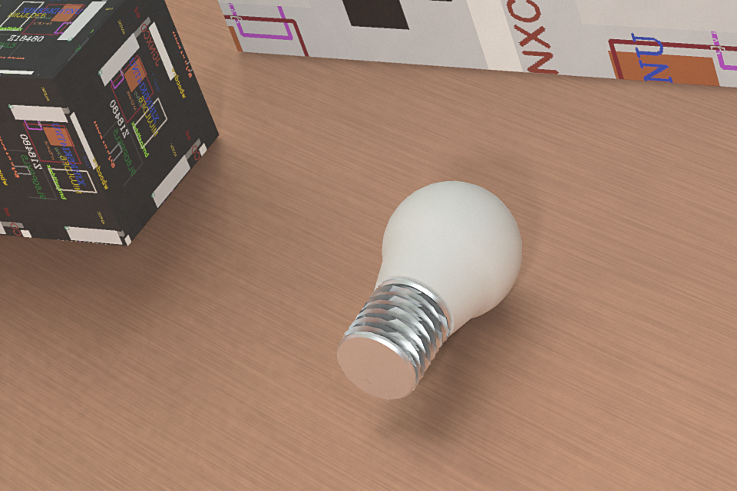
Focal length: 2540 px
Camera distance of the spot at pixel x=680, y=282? 29.5 inches
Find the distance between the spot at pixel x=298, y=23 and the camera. 35.8 inches
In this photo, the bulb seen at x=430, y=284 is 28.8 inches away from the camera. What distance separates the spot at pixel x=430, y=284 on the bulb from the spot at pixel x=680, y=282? 3 inches
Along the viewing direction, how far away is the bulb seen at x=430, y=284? 28.8 inches
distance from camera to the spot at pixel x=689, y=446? 27.2 inches
